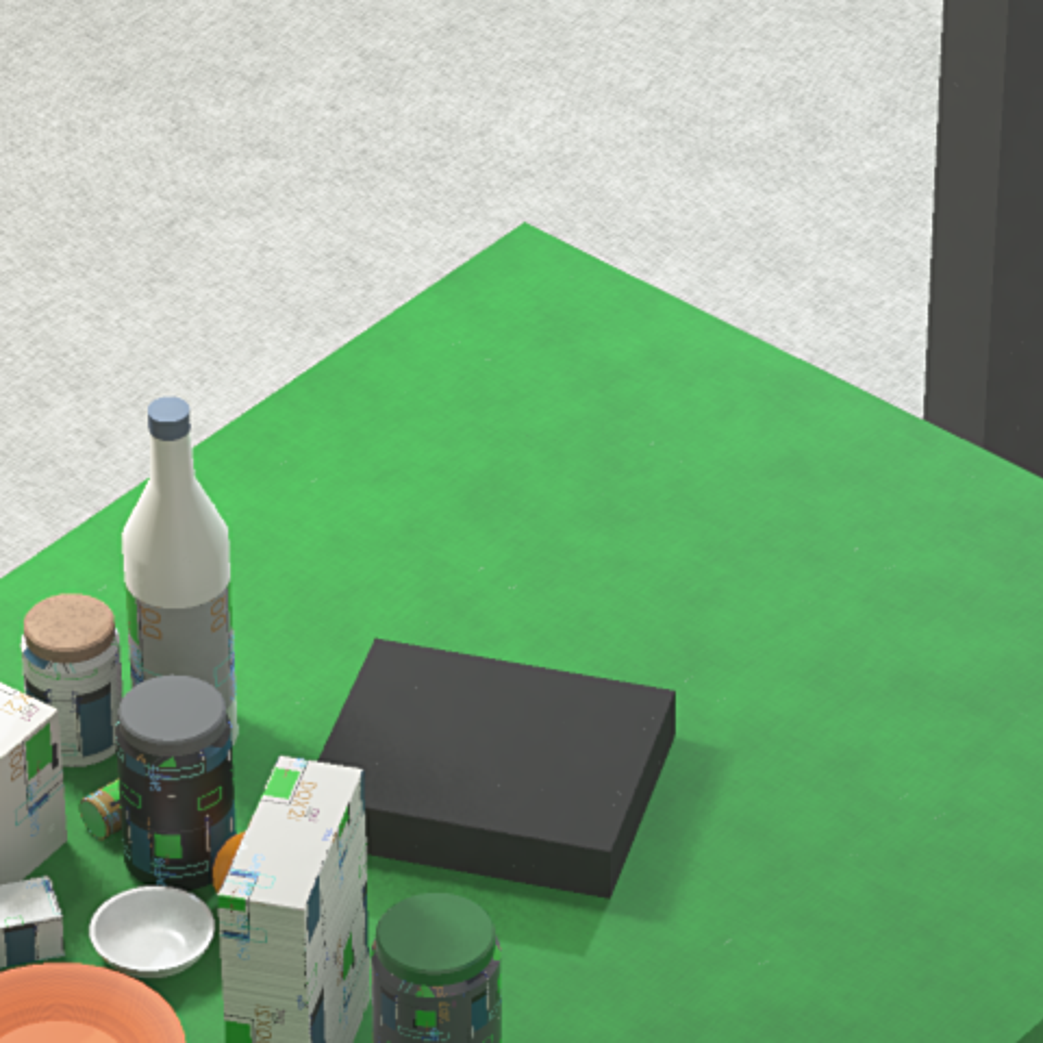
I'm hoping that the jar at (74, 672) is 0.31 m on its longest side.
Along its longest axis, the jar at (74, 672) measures 0.13 m.
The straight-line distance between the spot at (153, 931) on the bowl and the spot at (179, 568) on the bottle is 0.26 m.
